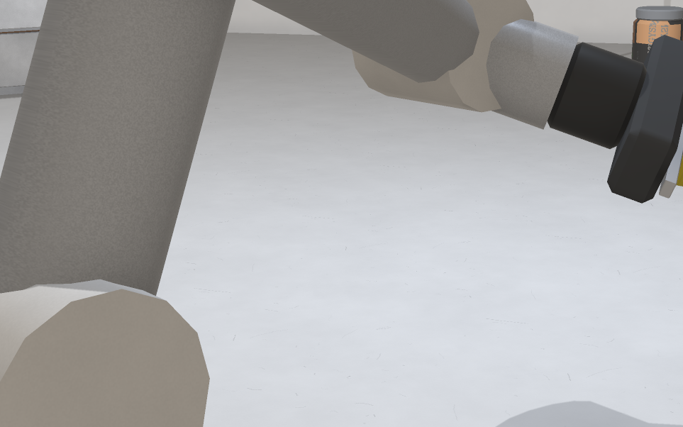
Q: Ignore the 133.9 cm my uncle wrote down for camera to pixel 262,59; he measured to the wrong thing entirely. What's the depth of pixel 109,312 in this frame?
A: Around 34.6 cm
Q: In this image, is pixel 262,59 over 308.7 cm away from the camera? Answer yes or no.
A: No
